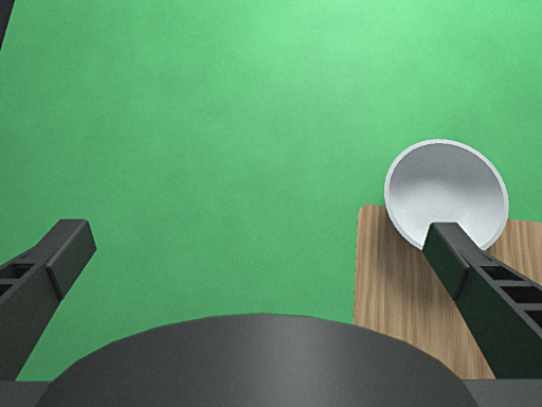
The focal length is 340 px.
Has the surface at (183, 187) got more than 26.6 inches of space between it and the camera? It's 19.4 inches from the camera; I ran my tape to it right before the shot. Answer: No.
